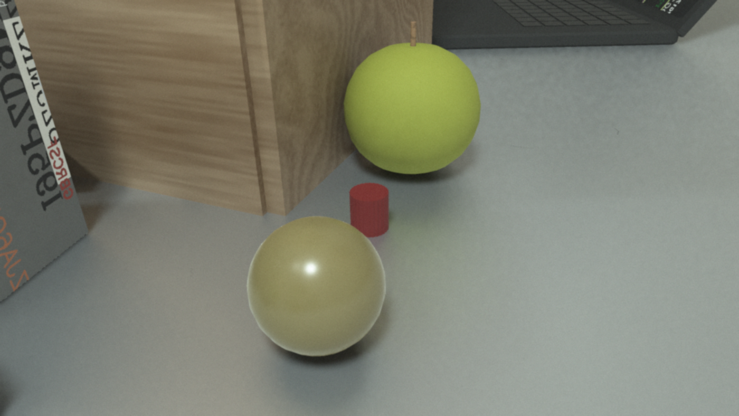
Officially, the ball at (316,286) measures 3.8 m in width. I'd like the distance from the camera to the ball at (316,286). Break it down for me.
3.8 m can't be right, so I'll go by the picture.
Real size: about 3.8 cm
Endpoints: (267, 335), (365, 236)
Size in the image = sqrt((365 - 267)^2 + (335 - 236)^2) = 139 px
Focal length: about 550 px
Depth = focal length * real size / size in the image = 550 * 3.8 / 139 = 15.0 cm
